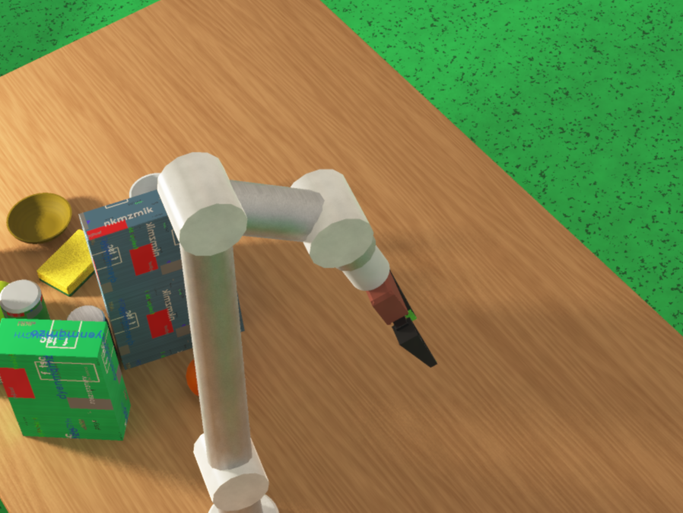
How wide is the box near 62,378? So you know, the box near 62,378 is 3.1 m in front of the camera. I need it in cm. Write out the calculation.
Depth: about 310.0 cm (as stated)
Edge pixels: (0, 377), (123, 381)
Apparent size = sqrt((123 - 0)^2 + (381 - 377)^2) = 123 px
Focal length: about 1590 px
Real size = depth * apparent size / focal length = 310.0 * 123 / 1590 = 24.0 cm
